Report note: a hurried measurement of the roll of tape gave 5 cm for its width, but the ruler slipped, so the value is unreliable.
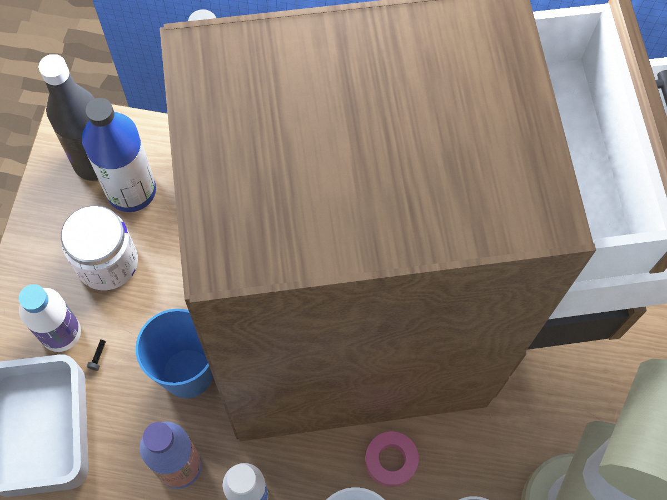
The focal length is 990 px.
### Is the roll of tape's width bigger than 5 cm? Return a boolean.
true

